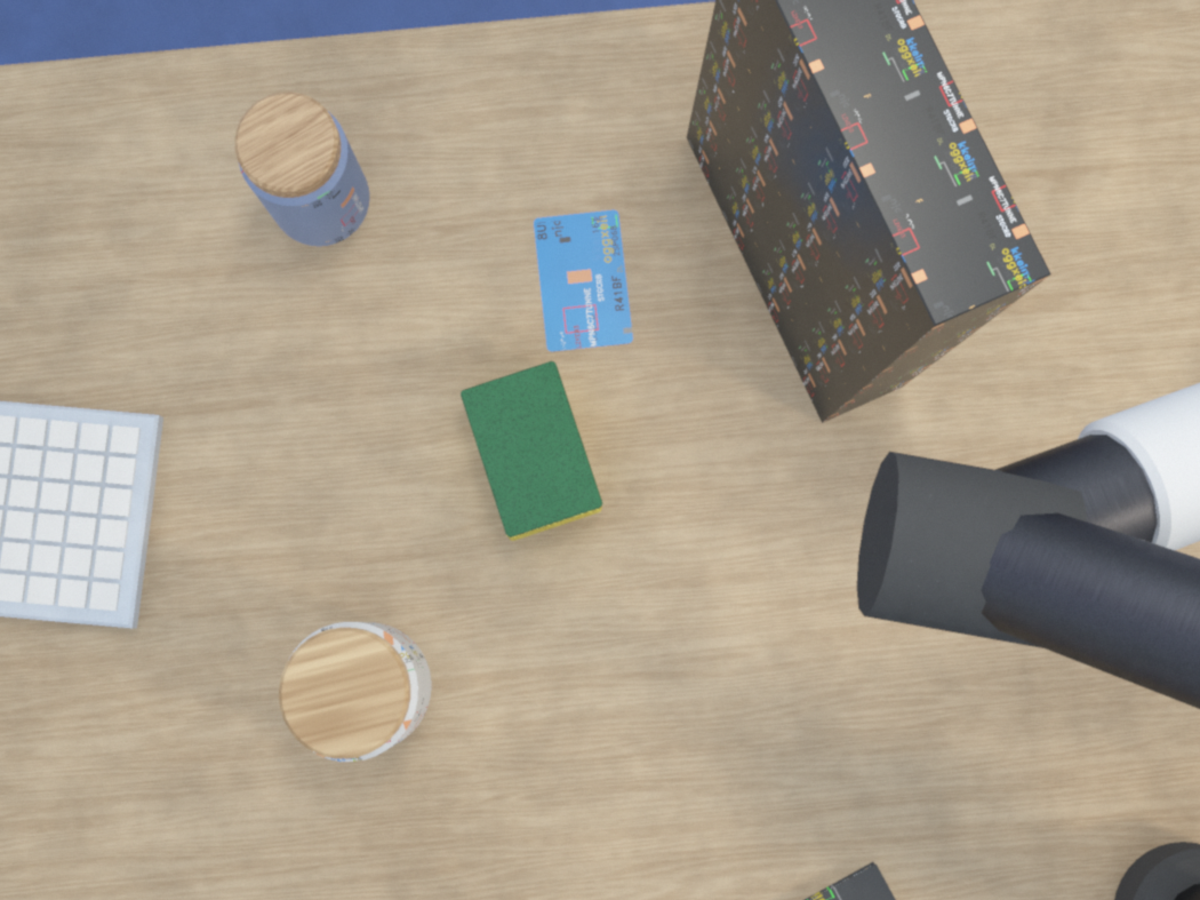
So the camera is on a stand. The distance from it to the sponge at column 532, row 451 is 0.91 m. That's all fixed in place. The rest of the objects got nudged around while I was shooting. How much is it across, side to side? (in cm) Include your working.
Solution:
Distance ≈ 91.0 cm (as stated)
Edges: (483, 466), (580, 434)
Span in the image = √((580 - 483)² + (466 - 434)²) = 102 px
Focal length ≈ 1440 px
True span = distance · span in the image / focal length = 91.0 · 102 / 1440 = 6.4 cm
